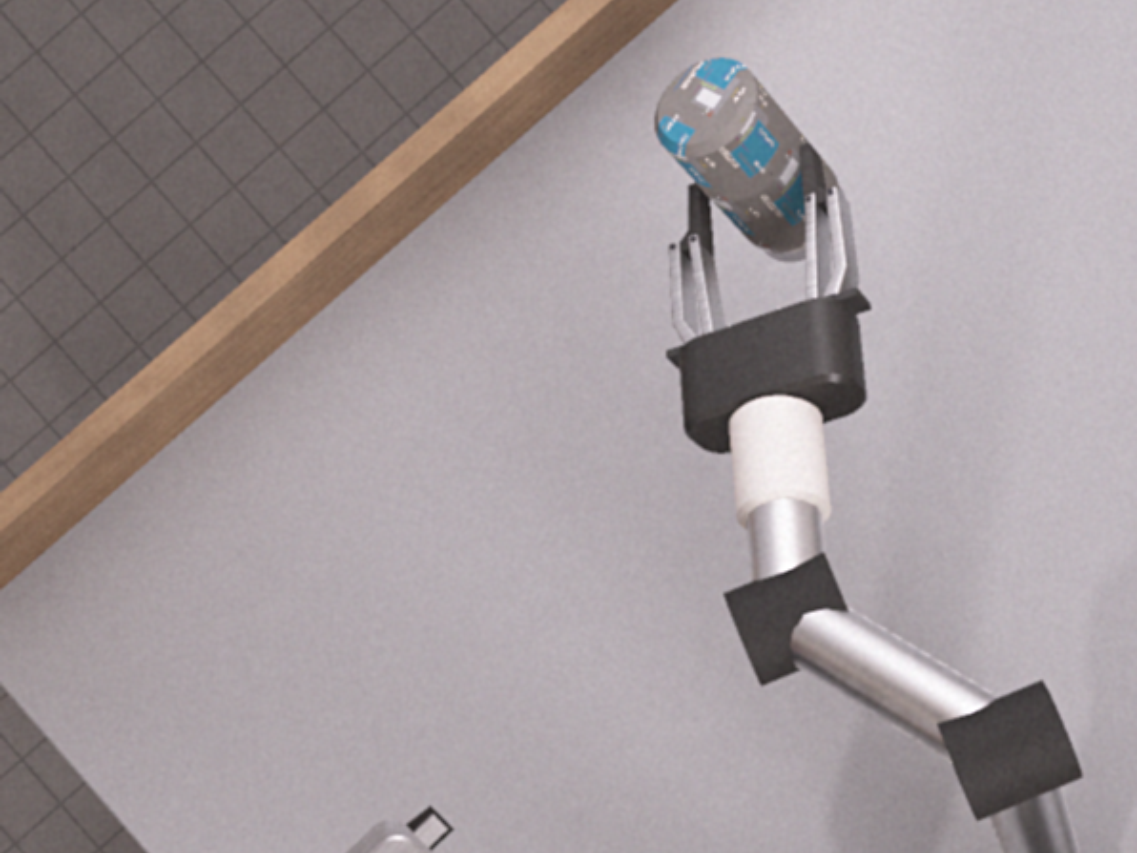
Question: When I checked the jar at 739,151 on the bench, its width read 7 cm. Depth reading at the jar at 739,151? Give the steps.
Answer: True span = 7.0 cm (from the question)
Edge pixels: (709, 195), (790, 122)
Apparent span = √((790 − 709)² + (195 − 122)²) = 109 px
Focal length ≈ 3010 px
Distance = focal length × true span / apparent span = 3010 × 7.0 / 109 = 193.3 cm
